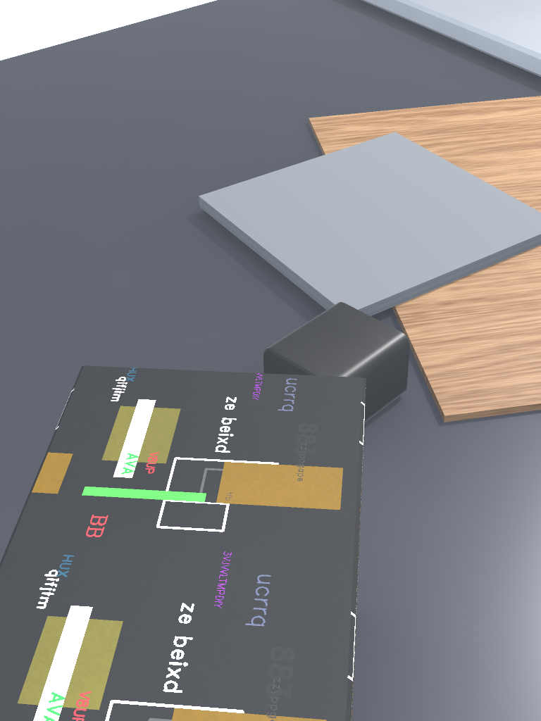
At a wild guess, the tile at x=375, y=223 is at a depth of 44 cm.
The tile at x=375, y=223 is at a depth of 39 cm.
